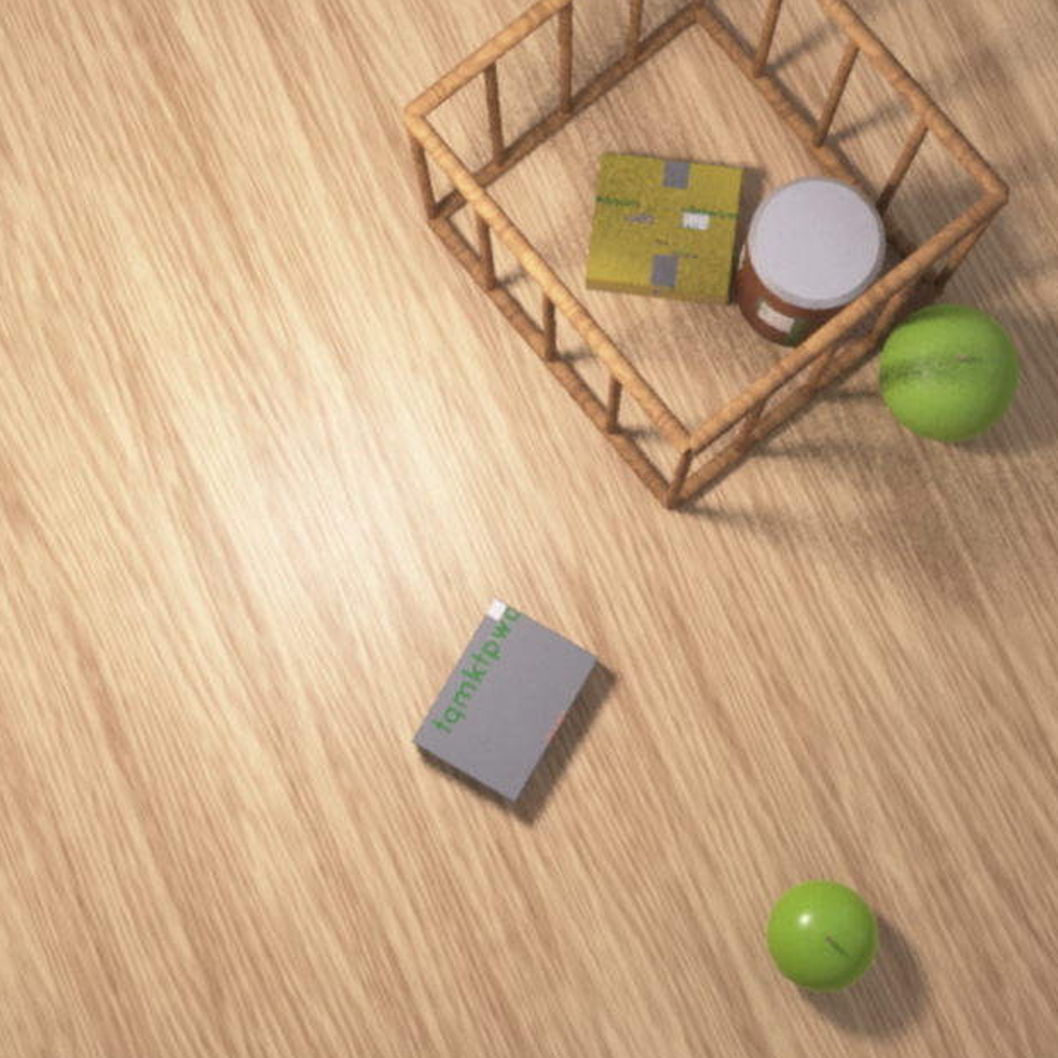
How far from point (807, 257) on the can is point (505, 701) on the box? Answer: Looks like 0.296 metres.
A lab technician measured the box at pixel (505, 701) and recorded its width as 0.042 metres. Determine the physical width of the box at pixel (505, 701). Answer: The answer is 0.042 metres.
